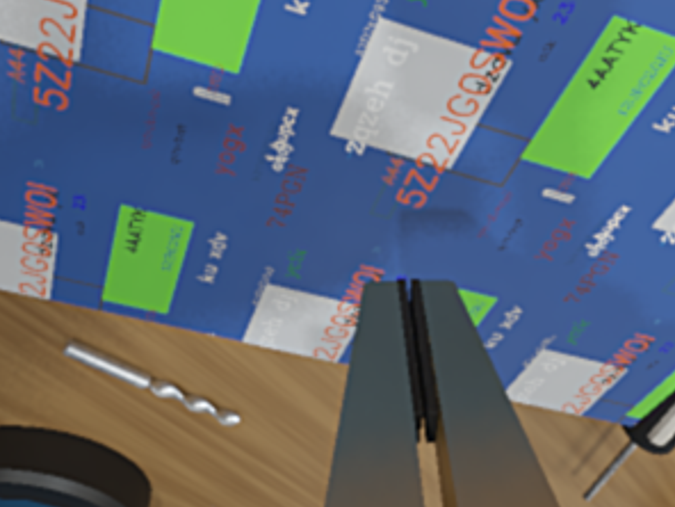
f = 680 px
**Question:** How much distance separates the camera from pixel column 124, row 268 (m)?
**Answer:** About 0.165 m.

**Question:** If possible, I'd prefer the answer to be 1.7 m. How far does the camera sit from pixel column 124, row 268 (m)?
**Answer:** About 0.165 m.

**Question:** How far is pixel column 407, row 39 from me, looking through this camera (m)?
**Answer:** About 0.118 m.

